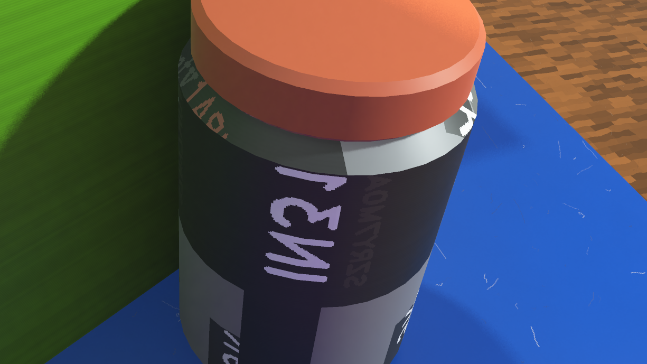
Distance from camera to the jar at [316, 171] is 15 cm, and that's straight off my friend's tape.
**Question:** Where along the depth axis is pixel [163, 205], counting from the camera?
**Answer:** ~22 cm

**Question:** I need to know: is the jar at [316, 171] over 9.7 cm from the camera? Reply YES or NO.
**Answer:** YES

